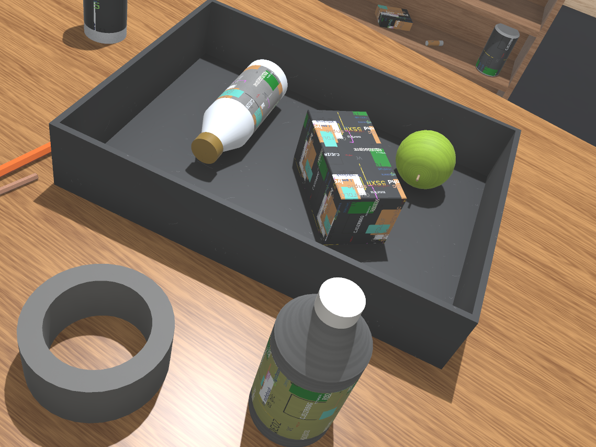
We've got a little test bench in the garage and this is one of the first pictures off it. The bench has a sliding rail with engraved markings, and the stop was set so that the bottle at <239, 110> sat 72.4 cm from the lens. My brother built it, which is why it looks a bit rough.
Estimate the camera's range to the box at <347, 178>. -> 65.8 cm from the camera.
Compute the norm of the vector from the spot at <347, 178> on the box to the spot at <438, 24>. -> 147.9 cm
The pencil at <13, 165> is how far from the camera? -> 65.6 cm.
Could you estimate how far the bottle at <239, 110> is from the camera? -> Using the given value, 72.4 cm.
